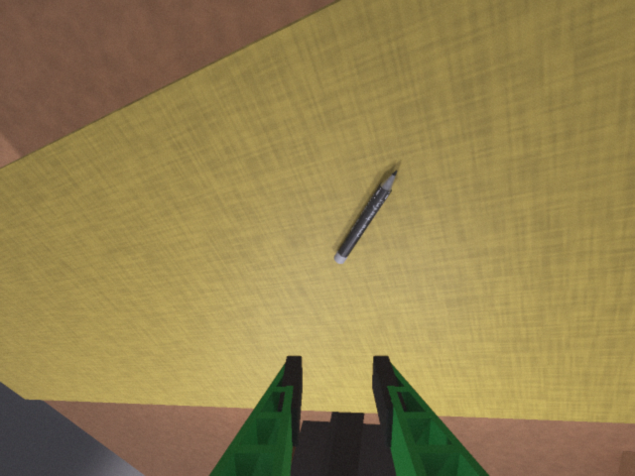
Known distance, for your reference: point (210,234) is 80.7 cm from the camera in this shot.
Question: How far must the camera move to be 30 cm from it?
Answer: Going by the figure you gave, it's 50.7 cm.

